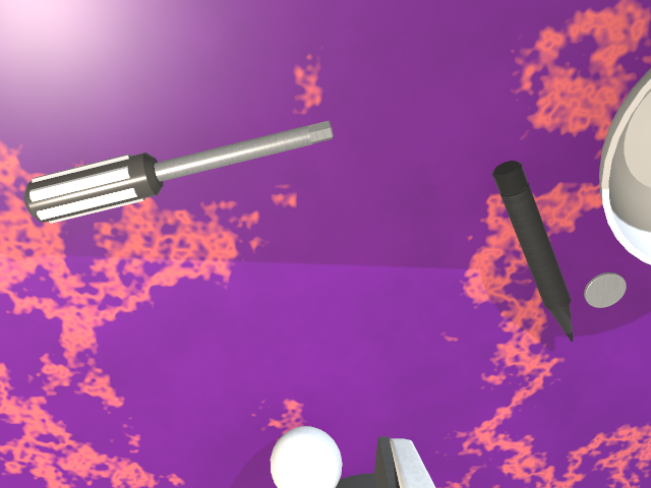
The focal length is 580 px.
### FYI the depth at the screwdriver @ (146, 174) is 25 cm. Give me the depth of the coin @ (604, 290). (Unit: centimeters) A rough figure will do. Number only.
33

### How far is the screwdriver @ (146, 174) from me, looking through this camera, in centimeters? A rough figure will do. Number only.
25

